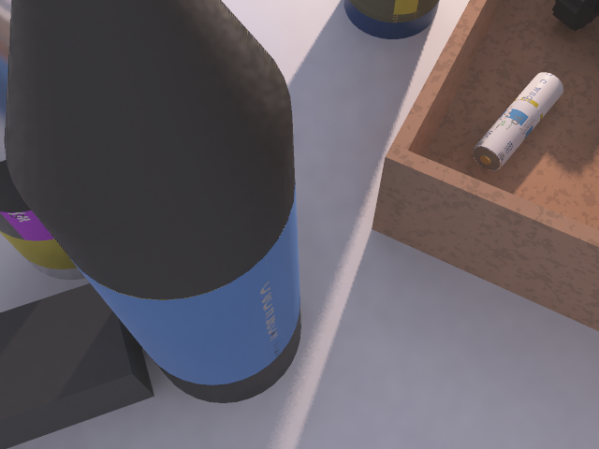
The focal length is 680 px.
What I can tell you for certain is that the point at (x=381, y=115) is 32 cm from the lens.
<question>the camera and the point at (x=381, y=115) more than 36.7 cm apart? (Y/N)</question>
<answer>N</answer>
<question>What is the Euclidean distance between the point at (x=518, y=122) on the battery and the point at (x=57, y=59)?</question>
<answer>23.4 cm</answer>
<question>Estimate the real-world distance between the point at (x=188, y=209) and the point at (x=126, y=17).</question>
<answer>3.8 cm</answer>
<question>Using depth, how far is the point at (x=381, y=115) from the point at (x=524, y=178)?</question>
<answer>7 cm</answer>
